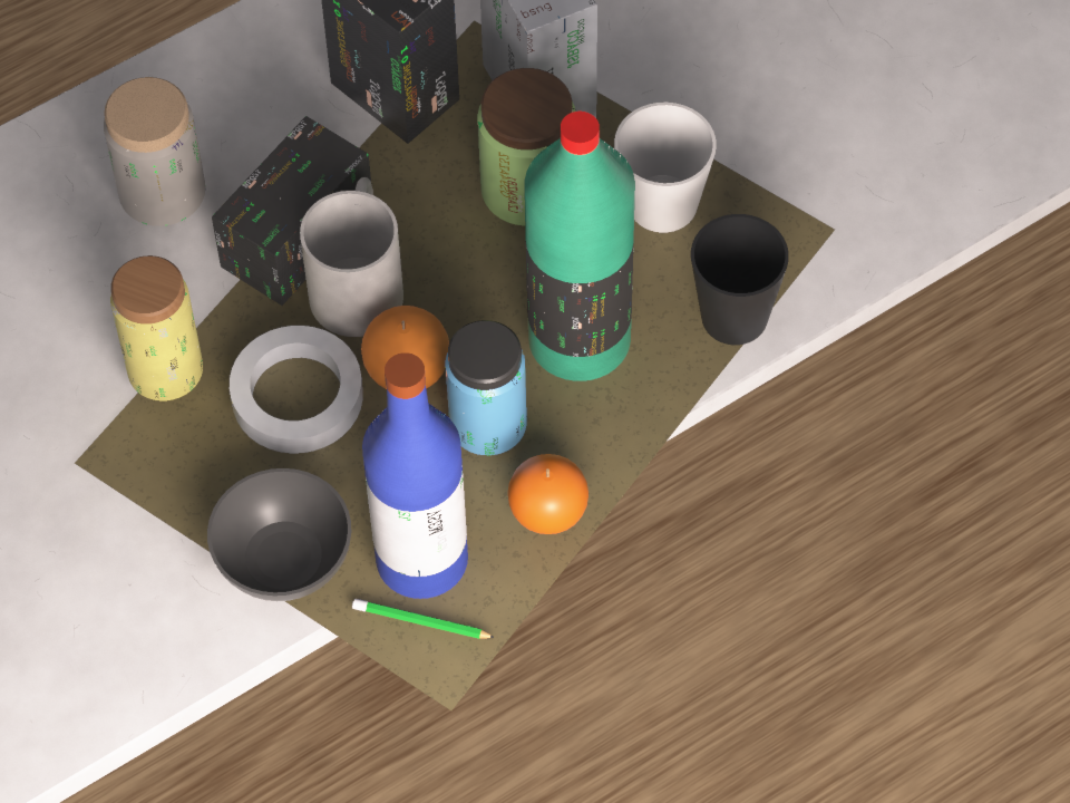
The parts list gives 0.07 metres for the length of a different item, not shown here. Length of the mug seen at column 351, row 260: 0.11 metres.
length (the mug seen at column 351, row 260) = 0.11 metres
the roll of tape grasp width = 0.1 metres
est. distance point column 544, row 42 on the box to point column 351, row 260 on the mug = 0.22 metres
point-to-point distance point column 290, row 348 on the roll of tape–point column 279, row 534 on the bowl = 0.15 metres
